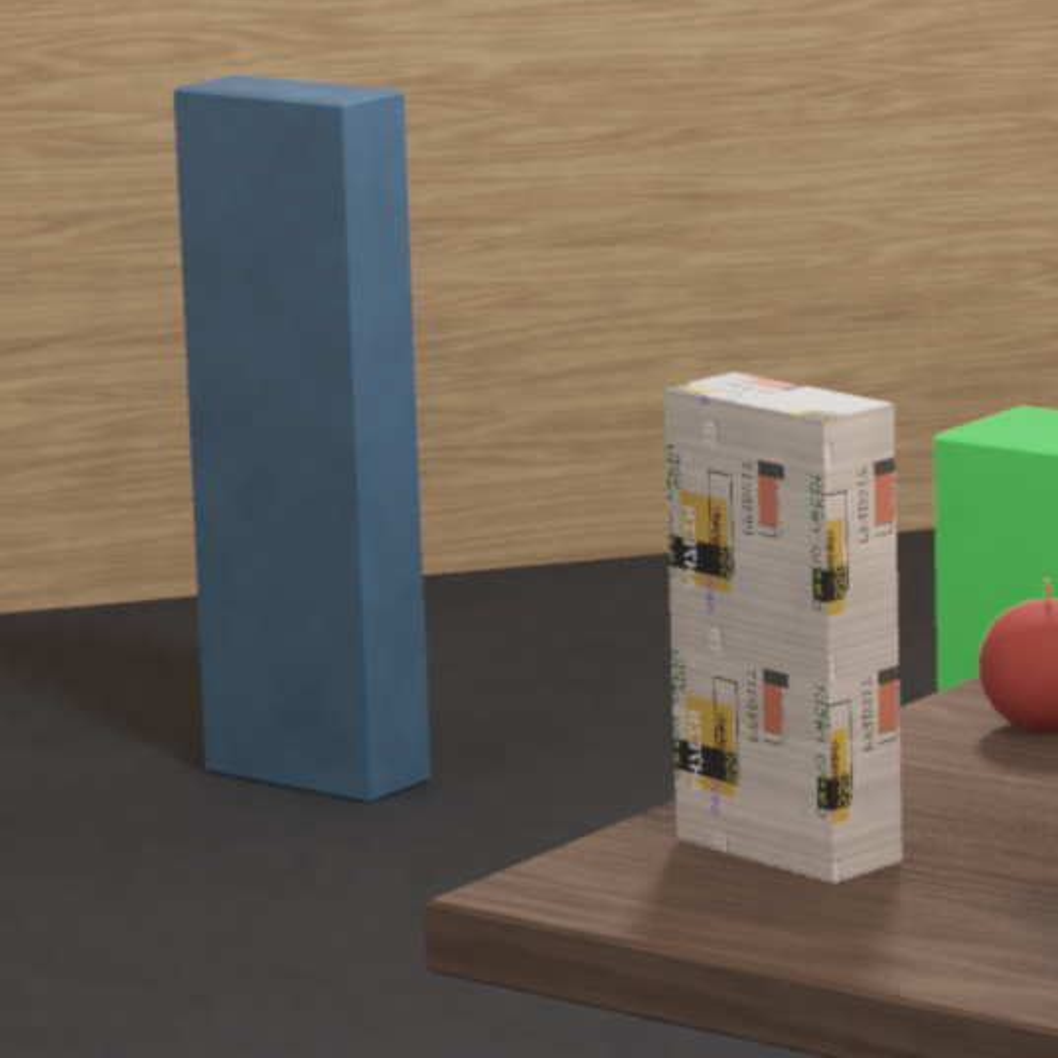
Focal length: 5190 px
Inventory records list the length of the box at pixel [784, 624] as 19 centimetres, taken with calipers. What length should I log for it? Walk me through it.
True size ~ 19.0 cm, as given
No estimate is needed, so the answer is 19.0 cm.
